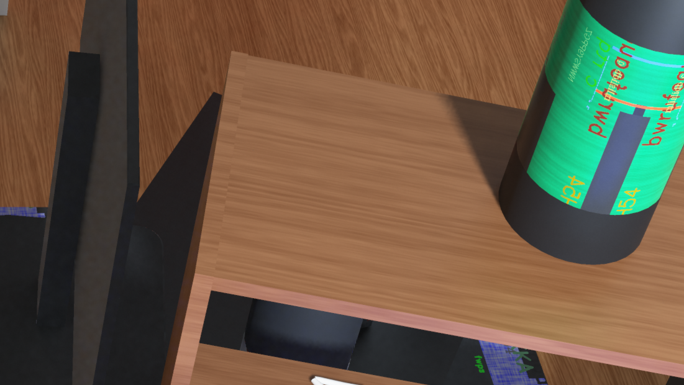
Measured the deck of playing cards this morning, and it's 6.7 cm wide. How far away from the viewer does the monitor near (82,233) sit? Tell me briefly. The monitor near (82,233) sits about 151.9 cm away.
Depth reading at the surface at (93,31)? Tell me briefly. 161.1 cm or so.
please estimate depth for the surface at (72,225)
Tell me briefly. The surface at (72,225) sits about 153.7 cm away.
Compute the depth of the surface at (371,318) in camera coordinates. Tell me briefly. Somewhere near 98.8 cm.
